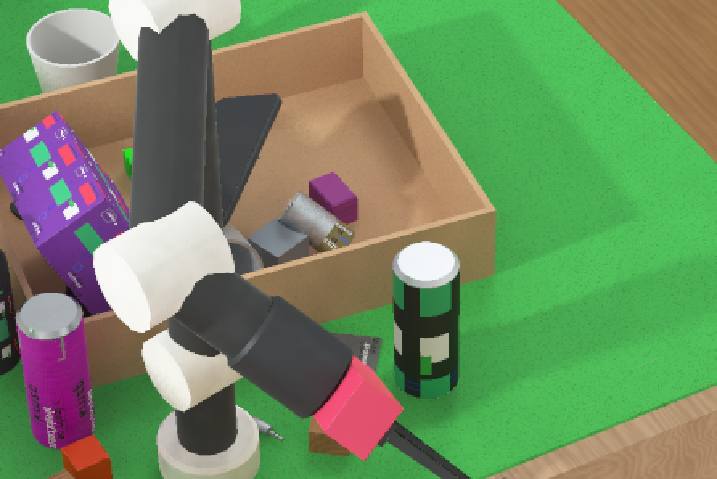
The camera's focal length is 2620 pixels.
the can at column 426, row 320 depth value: 2.1 m
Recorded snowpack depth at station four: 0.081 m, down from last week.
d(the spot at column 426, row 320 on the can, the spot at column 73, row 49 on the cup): 0.53 m
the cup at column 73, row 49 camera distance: 2.45 m
